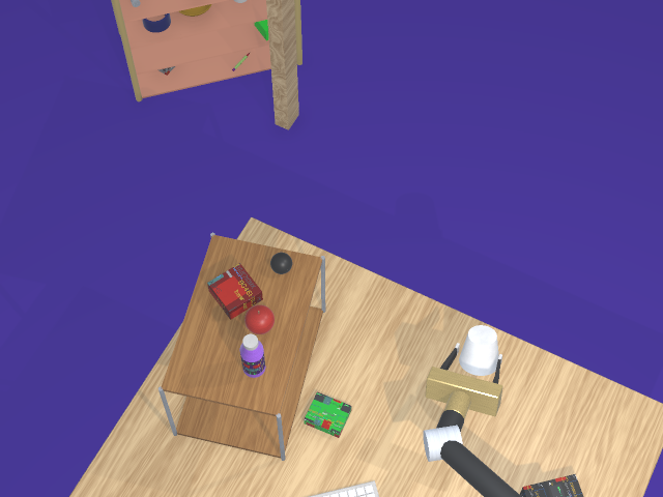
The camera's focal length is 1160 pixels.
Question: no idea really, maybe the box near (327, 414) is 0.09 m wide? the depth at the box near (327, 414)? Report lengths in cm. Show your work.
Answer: Physical span ≈ 8.6 cm
Opposite edges: (310, 407), (345, 422)
Span in pixels = sqrt((345 - 310)^2 + (422 - 407)^2) = 38 px
Distance = focal length * physical span / span in pixels = 1160 * 8.6 / 38 = 262.5 cm
